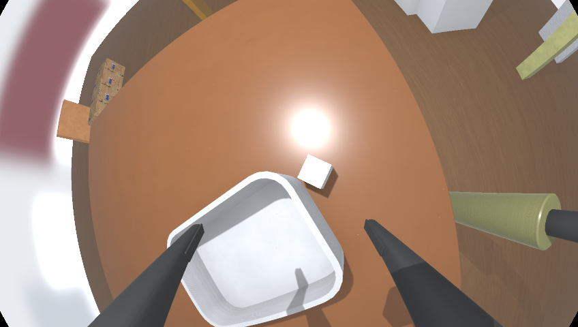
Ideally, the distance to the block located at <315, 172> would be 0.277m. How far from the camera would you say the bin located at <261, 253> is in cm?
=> 24.2 cm
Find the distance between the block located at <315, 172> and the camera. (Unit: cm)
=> 21 cm
